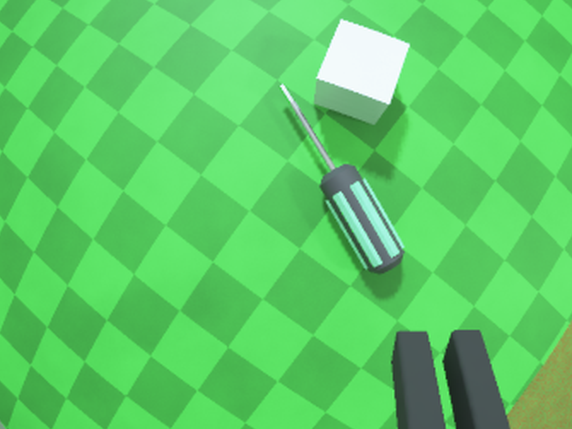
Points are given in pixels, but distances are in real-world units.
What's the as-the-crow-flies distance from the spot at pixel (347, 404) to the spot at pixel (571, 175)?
18 cm or so.
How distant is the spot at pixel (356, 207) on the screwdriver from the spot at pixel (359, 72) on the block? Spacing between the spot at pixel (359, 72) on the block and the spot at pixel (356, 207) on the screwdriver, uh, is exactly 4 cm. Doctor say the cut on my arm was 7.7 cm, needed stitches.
It's 4 cm.
